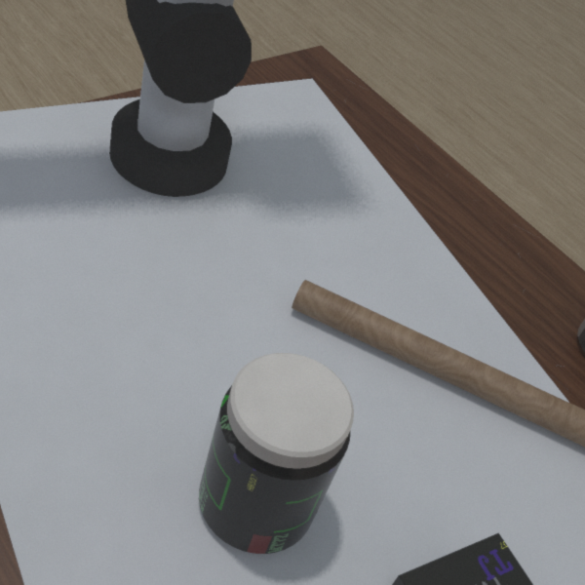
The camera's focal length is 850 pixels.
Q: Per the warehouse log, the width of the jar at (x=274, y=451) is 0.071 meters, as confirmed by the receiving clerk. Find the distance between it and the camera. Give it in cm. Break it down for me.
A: Actual span = 7.1 cm (as stated)
Endpoints: (215, 425), (331, 481)
Apparent span = √((331 − 215)² + (481 − 425)²) = 129 px
Depth = focal length × actual span / apparent span = 850 × 7.1 / 129 = 46.8 cm
